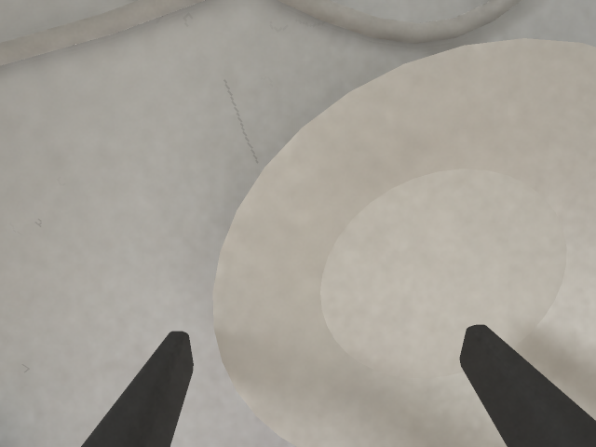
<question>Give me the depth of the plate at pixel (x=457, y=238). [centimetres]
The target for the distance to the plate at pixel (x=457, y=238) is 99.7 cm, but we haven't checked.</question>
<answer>10.8 cm</answer>
